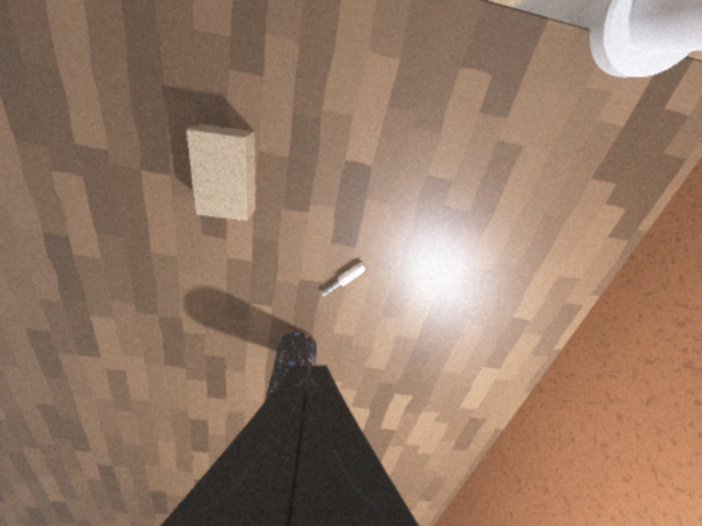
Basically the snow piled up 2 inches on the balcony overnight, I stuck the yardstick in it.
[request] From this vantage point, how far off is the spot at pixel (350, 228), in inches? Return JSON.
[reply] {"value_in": 14}
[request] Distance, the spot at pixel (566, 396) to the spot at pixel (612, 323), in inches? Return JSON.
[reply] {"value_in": 7}
